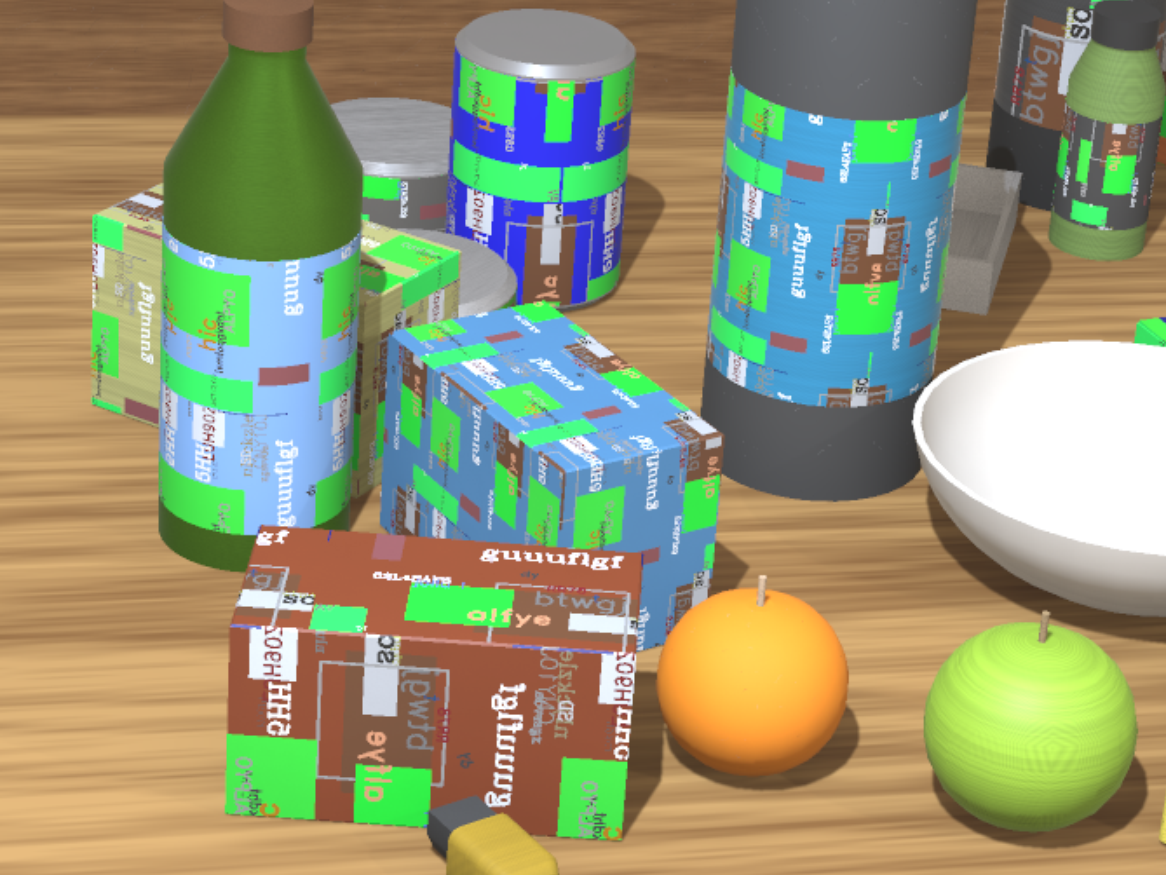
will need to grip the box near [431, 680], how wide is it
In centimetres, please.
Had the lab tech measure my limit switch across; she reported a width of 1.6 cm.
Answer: About 12.2 cm.
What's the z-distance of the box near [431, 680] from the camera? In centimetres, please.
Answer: About 103 cm.
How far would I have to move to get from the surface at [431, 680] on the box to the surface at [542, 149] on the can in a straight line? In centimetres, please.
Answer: About 38.1 cm.
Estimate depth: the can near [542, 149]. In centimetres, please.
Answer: About 136.8 cm.
